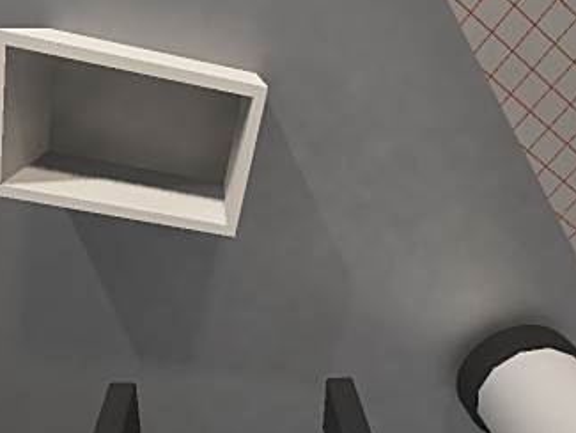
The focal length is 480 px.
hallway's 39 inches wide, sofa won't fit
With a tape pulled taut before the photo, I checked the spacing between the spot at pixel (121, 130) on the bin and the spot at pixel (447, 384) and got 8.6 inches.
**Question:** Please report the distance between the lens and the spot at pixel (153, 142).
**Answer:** 8 inches.

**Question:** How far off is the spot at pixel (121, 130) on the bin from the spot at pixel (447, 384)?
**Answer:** 8.6 inches.

